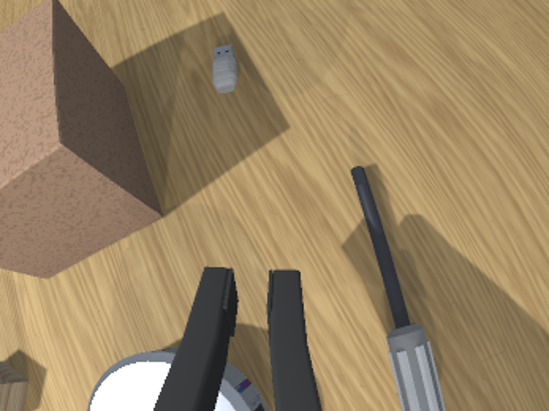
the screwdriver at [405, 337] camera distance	14.3 centimetres
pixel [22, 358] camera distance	18 centimetres
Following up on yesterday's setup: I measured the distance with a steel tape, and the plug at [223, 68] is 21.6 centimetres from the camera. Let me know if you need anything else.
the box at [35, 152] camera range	11.4 centimetres
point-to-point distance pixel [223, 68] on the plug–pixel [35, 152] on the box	13.4 centimetres
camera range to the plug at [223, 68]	21.6 centimetres
